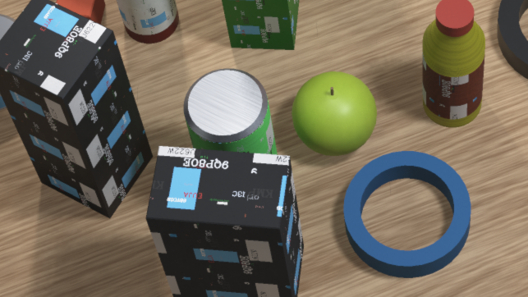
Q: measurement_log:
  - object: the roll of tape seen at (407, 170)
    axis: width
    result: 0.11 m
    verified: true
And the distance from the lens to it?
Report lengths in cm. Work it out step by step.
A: Real size = 11.0 cm, as given
Edge pixels: (344, 214), (470, 214)
Size in the image = 470 − 344 = 126 px
Focal length ≈ 1600 px
Depth = focal length × real size / size in the image = 1600 × 11.0 / 126 = 139.7 cm
